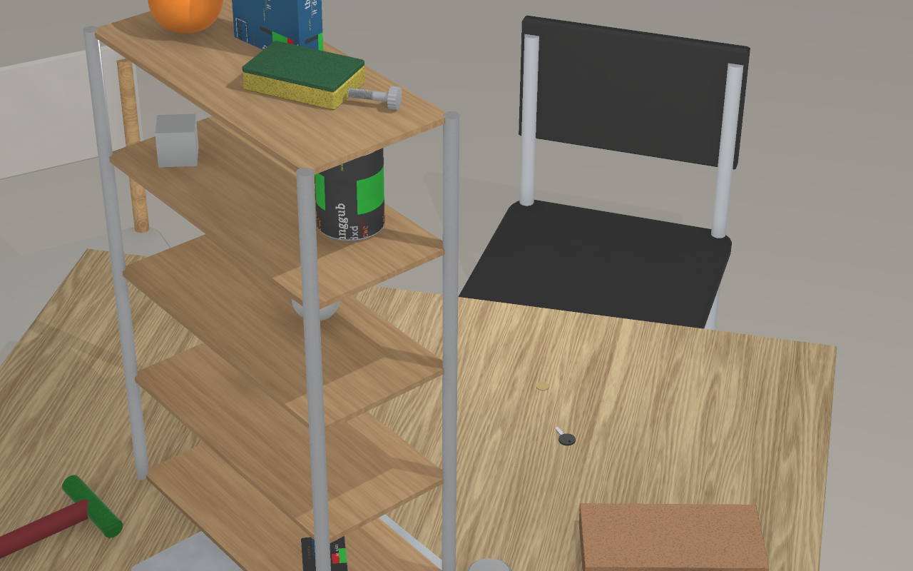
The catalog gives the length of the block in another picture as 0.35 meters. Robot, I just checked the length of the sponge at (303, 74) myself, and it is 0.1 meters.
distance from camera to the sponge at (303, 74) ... 1.56 meters
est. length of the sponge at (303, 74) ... 0.1 meters
